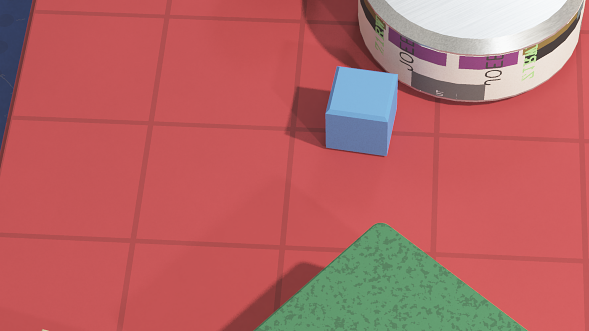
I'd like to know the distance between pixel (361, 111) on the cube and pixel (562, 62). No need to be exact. 3 inches
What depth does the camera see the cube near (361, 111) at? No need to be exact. 25 inches
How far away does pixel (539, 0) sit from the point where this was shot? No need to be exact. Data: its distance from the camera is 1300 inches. That 1300 inches doesn't fit this picture. I'd estimate 25 inches.
